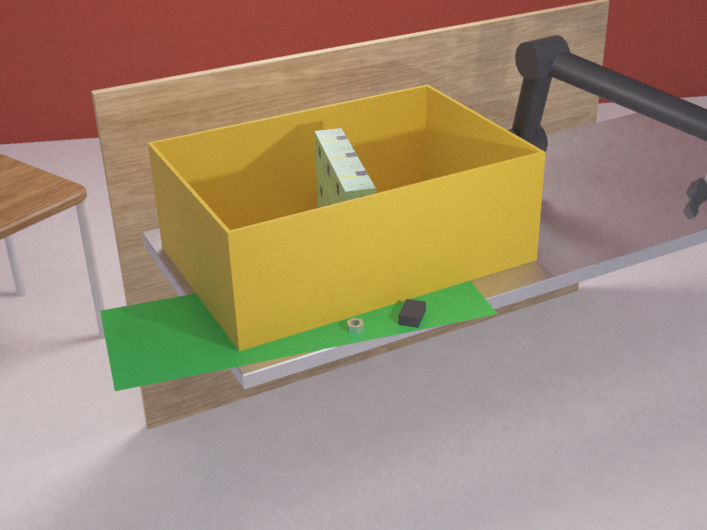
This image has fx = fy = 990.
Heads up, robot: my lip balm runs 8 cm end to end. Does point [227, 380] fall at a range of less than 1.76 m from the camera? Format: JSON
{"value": false}
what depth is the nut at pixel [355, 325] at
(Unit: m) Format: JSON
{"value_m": 1.66}
